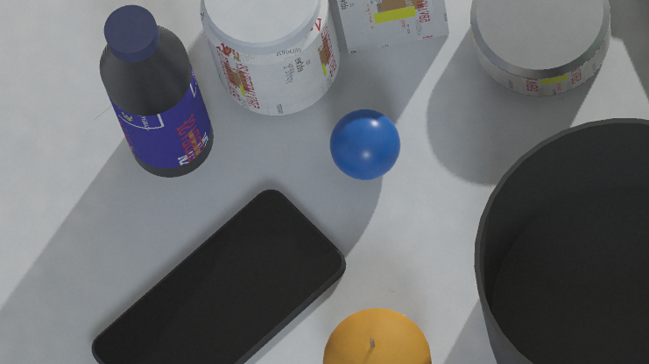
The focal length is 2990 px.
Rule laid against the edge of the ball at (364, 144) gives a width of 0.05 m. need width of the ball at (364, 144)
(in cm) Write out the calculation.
Real size = 5.0 cm (as stated)
There's nothing to calculate: the width is 5.0 cm.
